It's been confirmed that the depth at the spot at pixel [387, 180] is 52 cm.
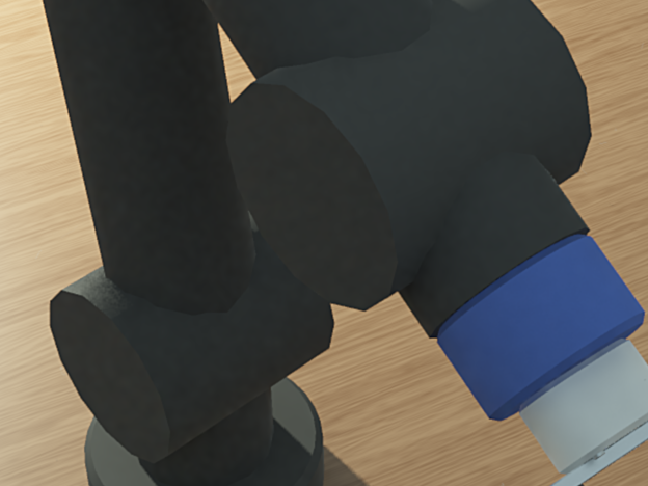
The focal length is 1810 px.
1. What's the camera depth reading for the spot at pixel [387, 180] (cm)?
That's 52 centimetres.
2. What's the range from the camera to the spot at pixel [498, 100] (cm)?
The depth is 54.3 centimetres.
